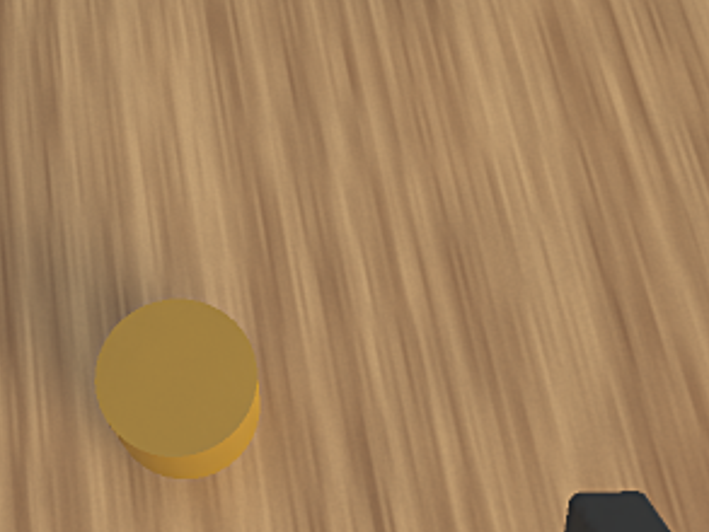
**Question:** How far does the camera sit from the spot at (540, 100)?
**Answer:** approx. 242 mm

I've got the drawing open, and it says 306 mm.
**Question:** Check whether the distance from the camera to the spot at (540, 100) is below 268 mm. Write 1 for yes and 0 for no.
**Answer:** 0

